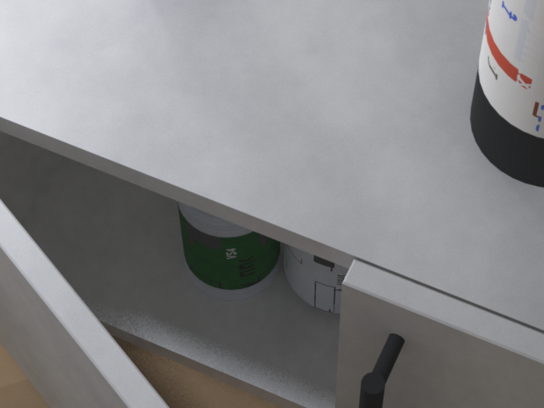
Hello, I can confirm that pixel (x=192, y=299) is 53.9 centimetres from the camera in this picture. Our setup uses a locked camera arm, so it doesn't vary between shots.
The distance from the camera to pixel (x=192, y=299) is 53.9 centimetres.
